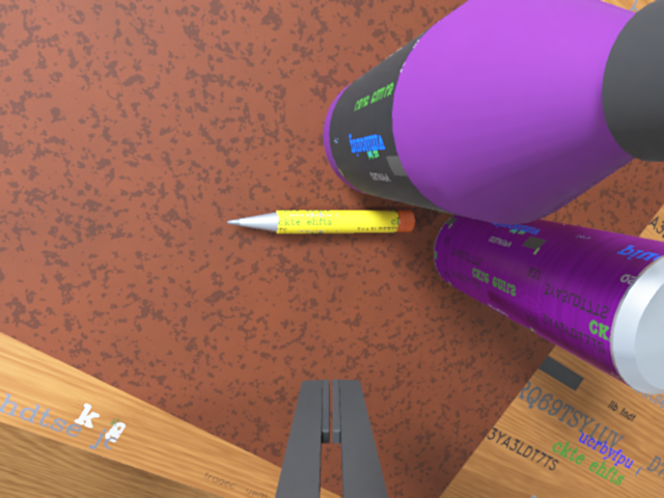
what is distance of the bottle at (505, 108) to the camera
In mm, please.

approx. 91 mm

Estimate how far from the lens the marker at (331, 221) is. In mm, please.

approx. 223 mm

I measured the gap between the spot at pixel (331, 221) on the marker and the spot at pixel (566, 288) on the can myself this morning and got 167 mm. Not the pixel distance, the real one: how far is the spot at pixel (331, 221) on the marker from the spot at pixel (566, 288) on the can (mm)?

167 mm

